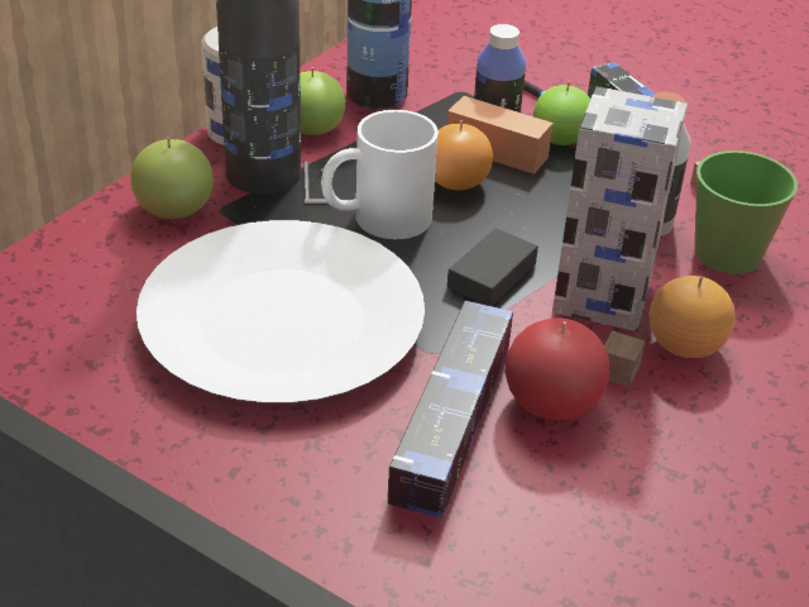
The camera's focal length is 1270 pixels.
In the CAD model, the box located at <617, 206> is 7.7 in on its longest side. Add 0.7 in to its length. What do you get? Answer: 8.4 in
